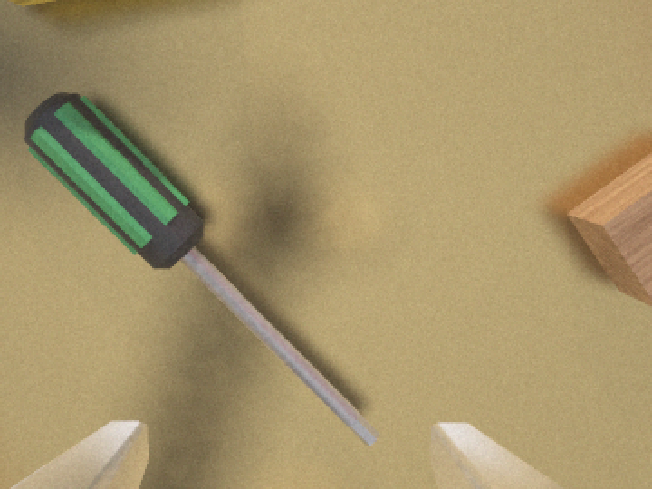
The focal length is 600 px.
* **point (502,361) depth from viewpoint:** 8 inches.
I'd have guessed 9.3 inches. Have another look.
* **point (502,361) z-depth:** 8 inches.
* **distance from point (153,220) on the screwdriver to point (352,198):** 2.4 inches.
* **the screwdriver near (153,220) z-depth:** 6.5 inches.
